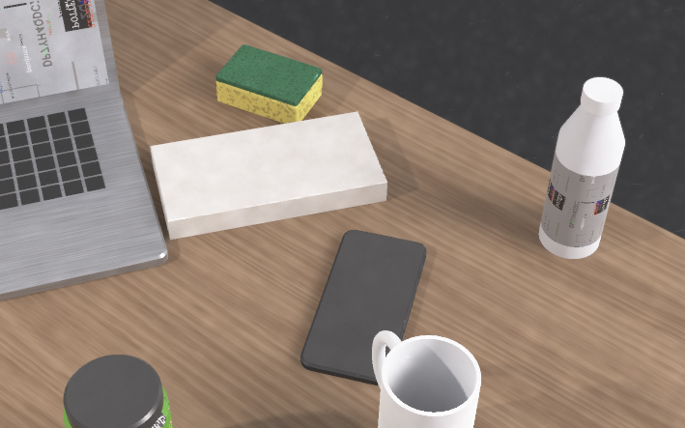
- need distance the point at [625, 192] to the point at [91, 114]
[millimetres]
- 1519 mm.
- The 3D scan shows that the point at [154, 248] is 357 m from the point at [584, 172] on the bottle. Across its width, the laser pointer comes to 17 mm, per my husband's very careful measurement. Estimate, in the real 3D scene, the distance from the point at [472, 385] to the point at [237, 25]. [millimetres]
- 555 mm.
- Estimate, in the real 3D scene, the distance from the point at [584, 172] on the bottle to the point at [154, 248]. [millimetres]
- That 357 m doesn't fit this picture. I'd estimate 357 mm.
